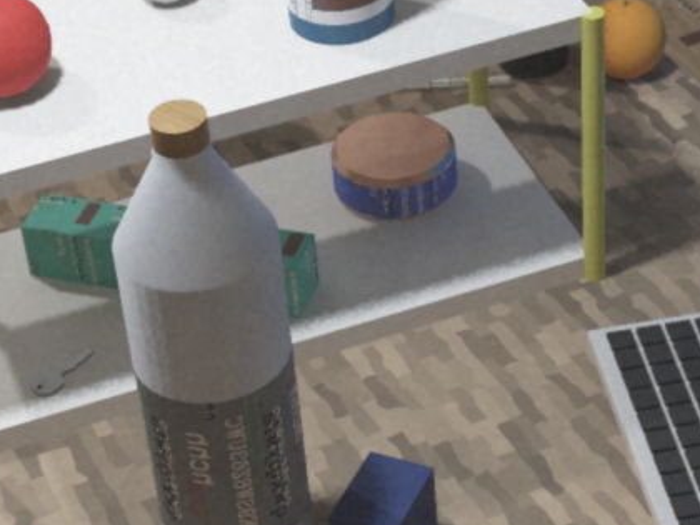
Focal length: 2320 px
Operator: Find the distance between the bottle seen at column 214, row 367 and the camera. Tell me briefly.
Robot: 1.216m or so.
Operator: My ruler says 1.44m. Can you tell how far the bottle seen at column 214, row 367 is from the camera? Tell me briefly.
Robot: 1.44m.
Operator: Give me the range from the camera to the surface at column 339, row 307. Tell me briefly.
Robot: 1.777m from the camera.
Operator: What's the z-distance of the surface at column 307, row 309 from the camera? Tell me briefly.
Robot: 1.778m from the camera.
